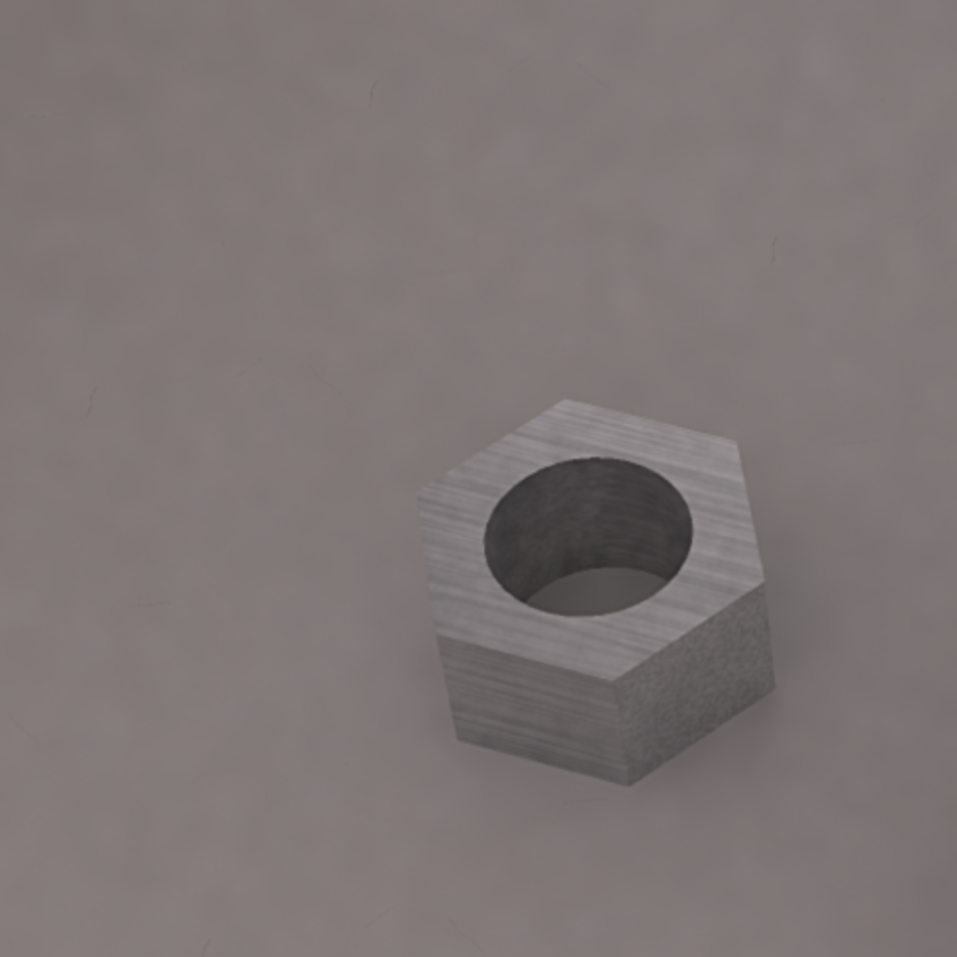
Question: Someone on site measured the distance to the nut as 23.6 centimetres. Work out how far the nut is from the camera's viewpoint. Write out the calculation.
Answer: Distance from the camera ≈ 23.6 cm, as given
No estimate is needed, so the answer is 23.6 cm.
